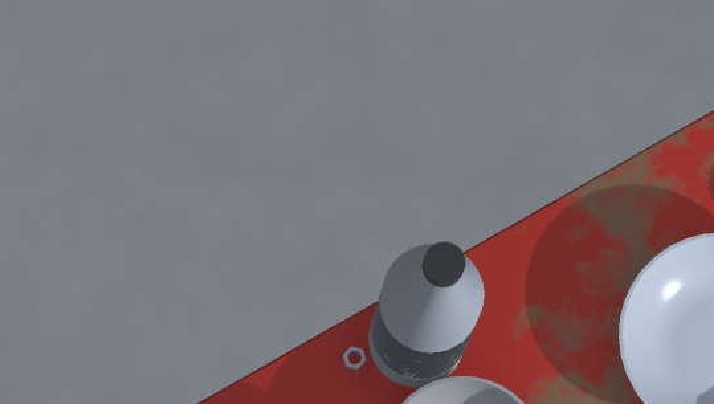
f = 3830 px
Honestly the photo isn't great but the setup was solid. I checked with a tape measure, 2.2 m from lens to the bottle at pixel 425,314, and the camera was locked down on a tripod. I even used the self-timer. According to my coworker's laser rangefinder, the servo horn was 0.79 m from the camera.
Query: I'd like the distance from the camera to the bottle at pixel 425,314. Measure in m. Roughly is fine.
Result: 2.2 m
